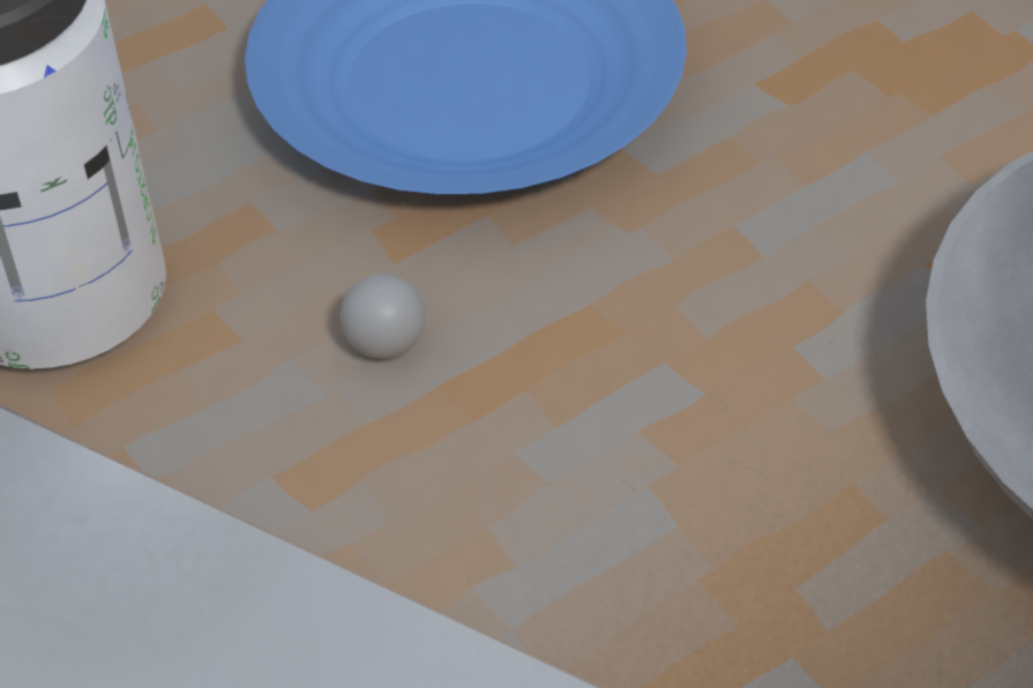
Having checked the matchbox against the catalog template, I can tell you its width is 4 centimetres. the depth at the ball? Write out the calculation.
Real size ≈ 2.4 cm
Opposite edges: (341, 316), (425, 316)
Size in pixels = 425 − 341 = 84 px
Focal length ≈ 1950 px
Depth = focal length × real size / size in pixels = 1950 × 2.4 / 84 = 55.7 cm
